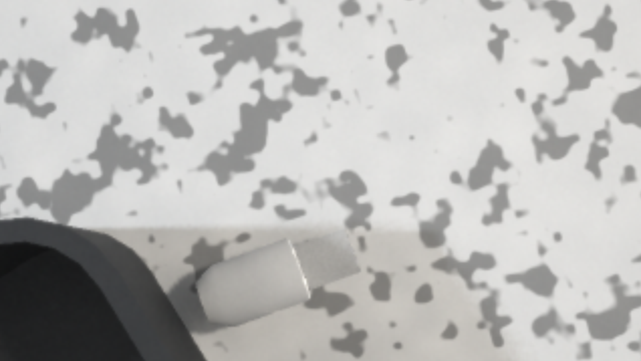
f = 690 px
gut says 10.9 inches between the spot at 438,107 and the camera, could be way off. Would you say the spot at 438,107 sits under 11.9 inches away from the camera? Yep.
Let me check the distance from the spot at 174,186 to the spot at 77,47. 2.1 inches.
